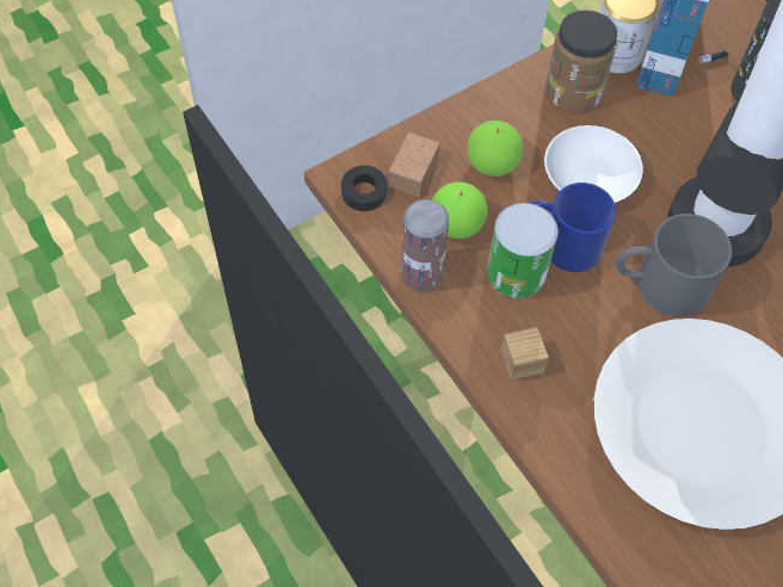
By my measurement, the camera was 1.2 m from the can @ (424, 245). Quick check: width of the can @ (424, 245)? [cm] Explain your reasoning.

Depth = 120.0 cm (from the question)
Opposite edges: (403, 243), (445, 246)
Size in the image = √((445 - 403)² + (246 - 243)²) = 42 px
Focal length ≈ 1060 px
Physical size = depth × size in the image / focal length = 120.0 × 42 / 1060 = 4.8 cm
